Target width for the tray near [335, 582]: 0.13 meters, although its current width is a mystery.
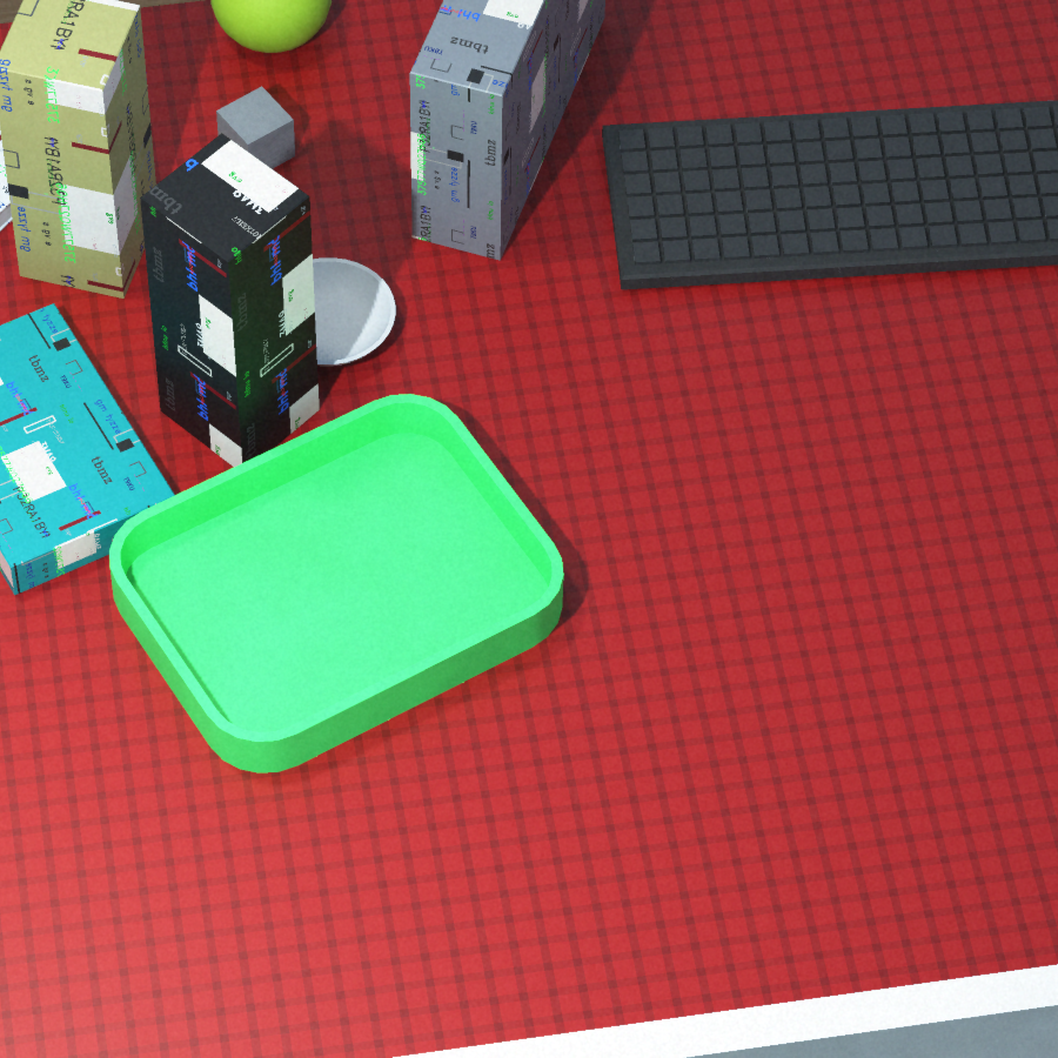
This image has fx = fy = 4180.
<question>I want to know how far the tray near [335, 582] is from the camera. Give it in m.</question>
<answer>2.52 meters</answer>
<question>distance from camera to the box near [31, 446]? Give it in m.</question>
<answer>2.54 meters</answer>
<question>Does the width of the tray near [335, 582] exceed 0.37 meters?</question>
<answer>No</answer>
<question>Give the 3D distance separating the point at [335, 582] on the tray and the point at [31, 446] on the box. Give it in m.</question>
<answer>0.21 meters</answer>
